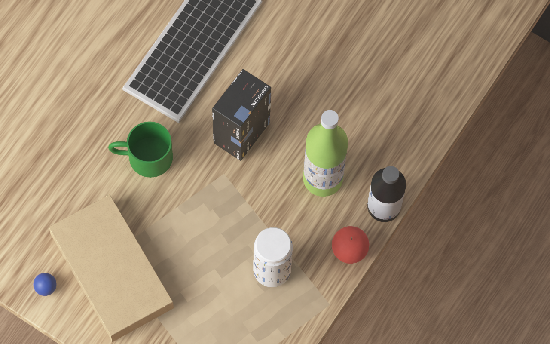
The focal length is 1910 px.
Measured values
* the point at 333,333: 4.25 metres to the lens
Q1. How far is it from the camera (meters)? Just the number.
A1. 4.25

